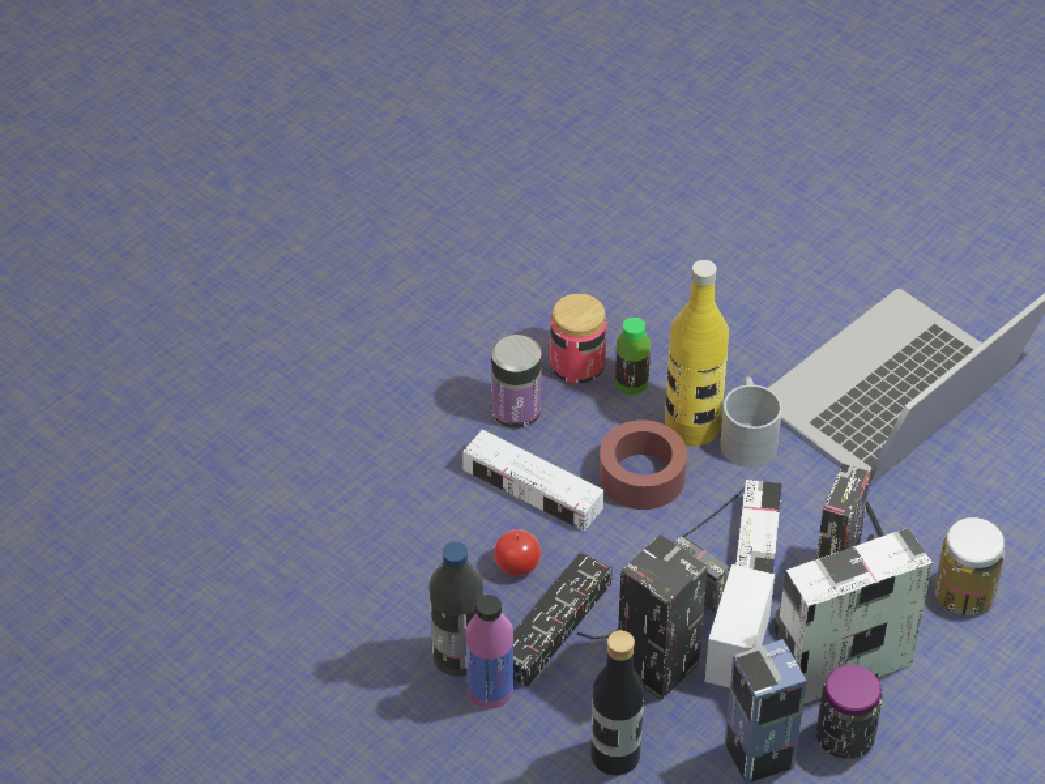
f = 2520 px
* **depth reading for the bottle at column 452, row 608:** 303 centimeters
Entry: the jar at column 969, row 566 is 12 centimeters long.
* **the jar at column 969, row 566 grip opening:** 7 centimeters
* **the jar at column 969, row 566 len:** 12 centimeters
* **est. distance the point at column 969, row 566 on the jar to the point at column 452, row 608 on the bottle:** 62 centimeters
